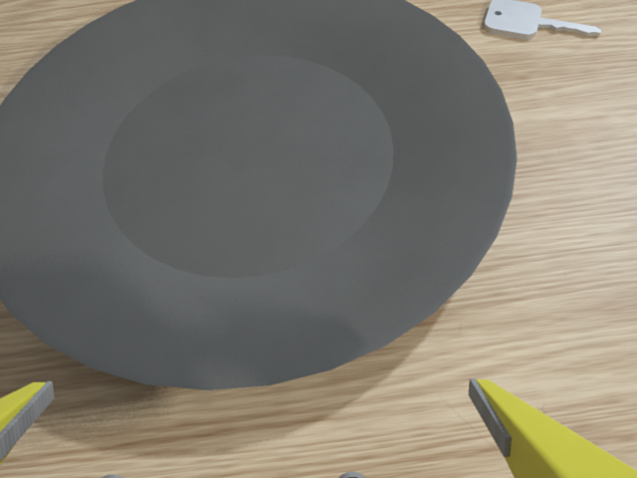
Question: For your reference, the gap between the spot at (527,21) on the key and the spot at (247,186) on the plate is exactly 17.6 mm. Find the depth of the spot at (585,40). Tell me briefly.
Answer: 28.3 centimeters, roughly.

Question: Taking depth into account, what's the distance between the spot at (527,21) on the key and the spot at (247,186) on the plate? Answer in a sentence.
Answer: I think there's been a mix-up: it looks like 17.6 centimeters, not 17.6 mm.

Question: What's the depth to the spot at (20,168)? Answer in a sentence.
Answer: I'd say 23.3 centimeters.

